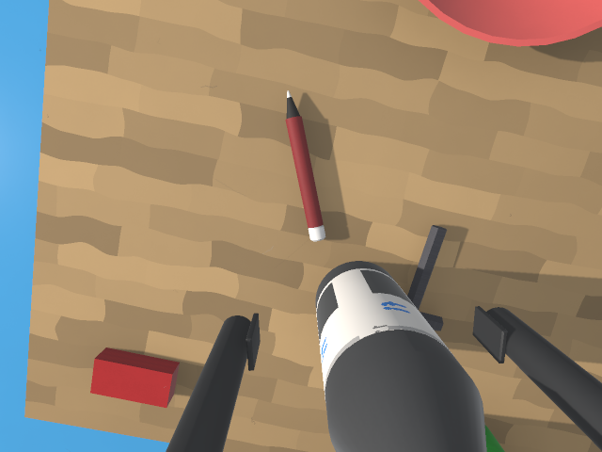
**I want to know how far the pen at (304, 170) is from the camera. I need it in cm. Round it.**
19

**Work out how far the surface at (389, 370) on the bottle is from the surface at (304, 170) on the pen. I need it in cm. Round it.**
11

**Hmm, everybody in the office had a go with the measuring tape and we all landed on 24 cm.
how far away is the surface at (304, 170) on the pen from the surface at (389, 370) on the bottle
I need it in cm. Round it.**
24

